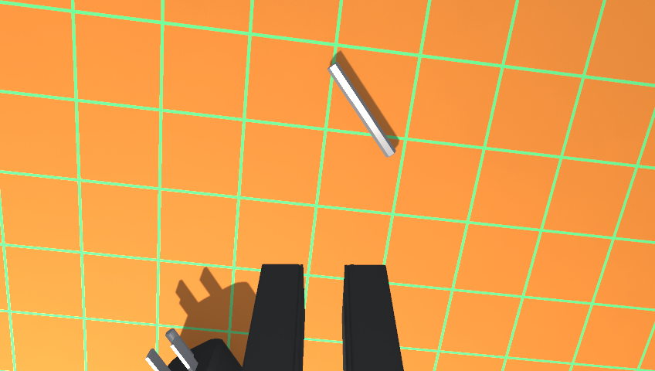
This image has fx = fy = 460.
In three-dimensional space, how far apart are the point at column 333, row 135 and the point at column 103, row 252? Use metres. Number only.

0.117

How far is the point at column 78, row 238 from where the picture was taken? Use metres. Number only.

0.204

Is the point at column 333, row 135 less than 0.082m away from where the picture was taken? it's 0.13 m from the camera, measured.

No

